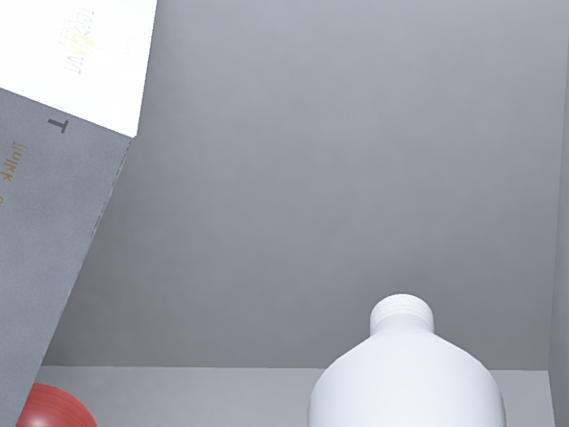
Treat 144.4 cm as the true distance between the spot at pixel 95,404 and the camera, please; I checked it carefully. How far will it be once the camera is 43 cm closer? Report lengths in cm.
101.4 cm

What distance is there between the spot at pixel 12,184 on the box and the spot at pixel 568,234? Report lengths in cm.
42.5 cm

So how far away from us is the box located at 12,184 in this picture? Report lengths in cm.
102.1 cm

